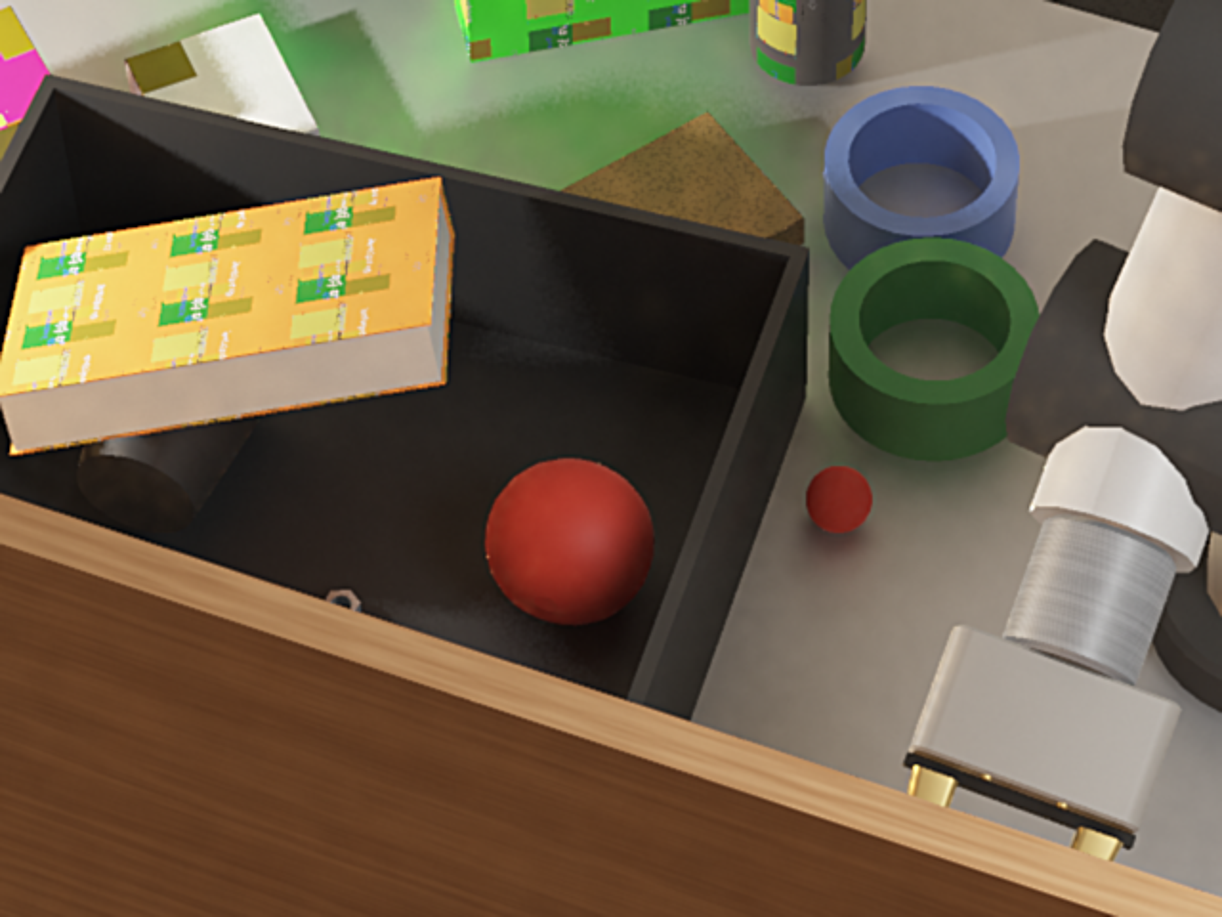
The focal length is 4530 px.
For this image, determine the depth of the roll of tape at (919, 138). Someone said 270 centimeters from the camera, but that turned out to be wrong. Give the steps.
Actual size ≈ 9.9 cm
Opposite edges: (826, 181), (1018, 167)
Apparent size = √((1018 - 826)² + (181 - 167)²) = 193 px
Depth = focal length · actual size / apparent size = 4530 · 9.9 / 193 = 232.4 cm
